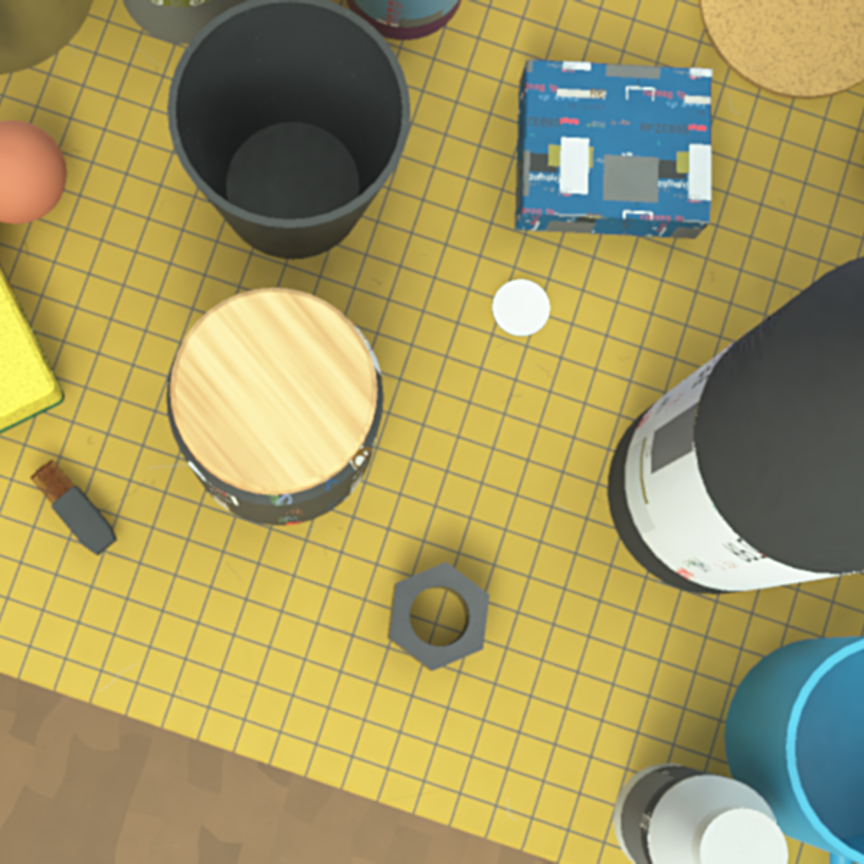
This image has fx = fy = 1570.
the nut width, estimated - 45 mm.
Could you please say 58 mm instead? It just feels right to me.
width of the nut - 45 mm.
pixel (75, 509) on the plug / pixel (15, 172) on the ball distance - 140 mm.
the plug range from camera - 647 mm.
